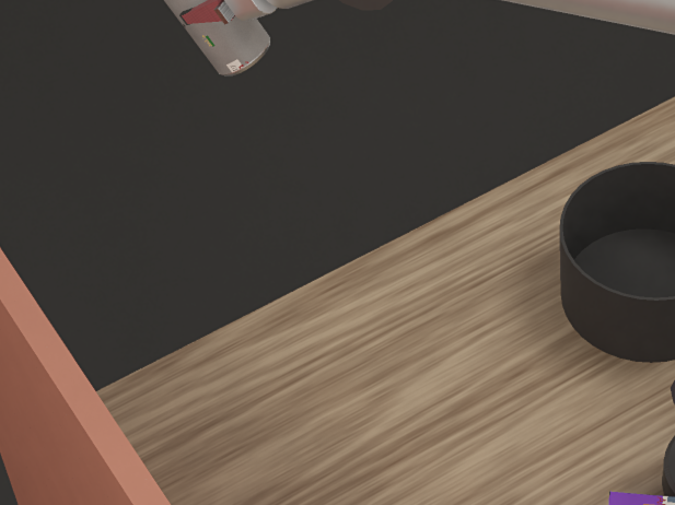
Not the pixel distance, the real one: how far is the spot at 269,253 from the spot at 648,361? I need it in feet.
3.4 ft

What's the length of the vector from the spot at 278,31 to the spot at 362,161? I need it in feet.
1 ft

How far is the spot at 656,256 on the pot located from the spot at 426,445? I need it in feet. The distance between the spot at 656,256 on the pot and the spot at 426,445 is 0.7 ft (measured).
0.7 ft

